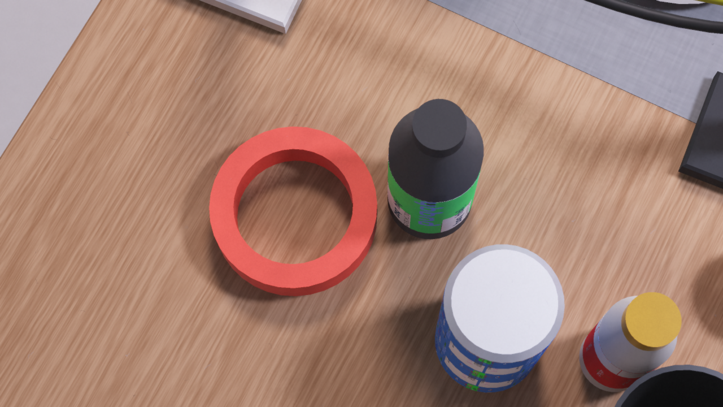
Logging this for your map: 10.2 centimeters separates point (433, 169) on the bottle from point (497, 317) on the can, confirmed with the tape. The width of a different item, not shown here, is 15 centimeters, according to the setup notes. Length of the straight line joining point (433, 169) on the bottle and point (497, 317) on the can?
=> According to the information above, 10.2 centimeters.
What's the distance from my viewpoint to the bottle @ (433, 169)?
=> That's 81.3 centimeters.
